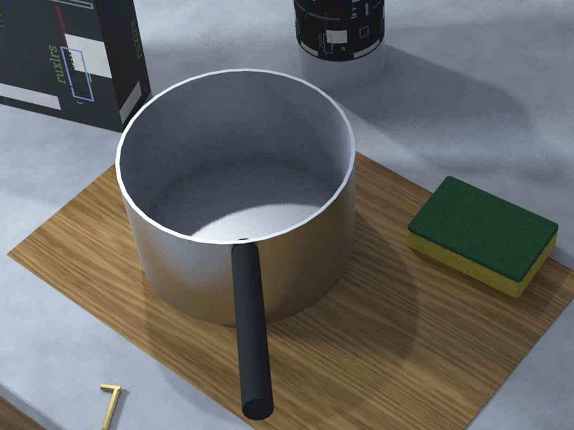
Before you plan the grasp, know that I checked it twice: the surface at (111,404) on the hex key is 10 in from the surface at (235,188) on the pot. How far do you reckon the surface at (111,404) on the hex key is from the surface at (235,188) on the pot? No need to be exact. 10 in
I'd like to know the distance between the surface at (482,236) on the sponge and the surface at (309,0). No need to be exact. about 11 in
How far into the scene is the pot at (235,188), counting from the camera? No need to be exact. about 47 in
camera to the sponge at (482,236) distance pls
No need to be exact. about 44 in
